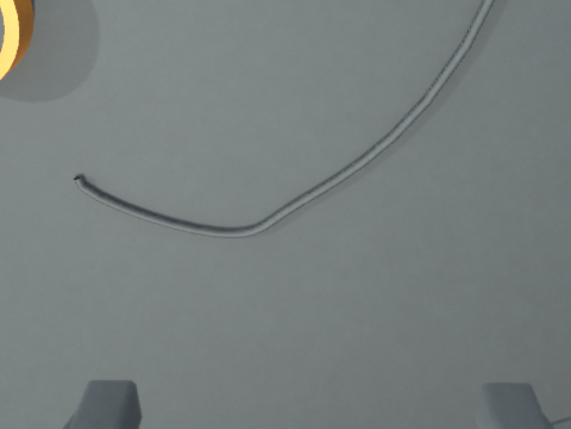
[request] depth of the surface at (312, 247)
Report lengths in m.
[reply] 0.452
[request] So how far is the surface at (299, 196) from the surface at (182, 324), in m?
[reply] 0.142
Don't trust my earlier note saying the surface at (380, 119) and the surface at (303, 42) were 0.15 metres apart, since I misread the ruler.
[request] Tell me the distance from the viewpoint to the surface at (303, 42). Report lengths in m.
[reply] 0.378
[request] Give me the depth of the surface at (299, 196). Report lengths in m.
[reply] 0.431
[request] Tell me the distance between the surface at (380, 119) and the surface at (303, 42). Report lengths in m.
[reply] 0.069
